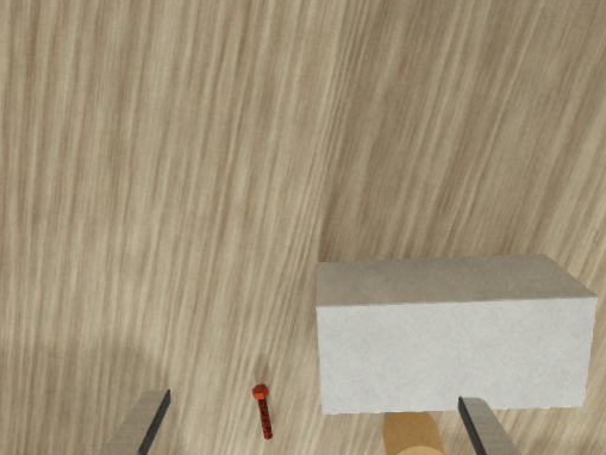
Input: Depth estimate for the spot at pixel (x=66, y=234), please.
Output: approx. 7.8in
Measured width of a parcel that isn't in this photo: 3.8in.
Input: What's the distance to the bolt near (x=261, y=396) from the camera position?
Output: approx. 8.3in
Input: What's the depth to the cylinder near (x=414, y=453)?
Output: approx. 7.7in
